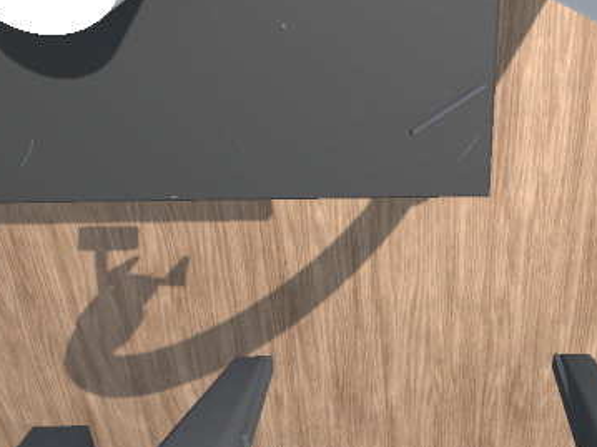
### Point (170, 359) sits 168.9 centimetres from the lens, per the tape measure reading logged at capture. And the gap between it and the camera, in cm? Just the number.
168.9

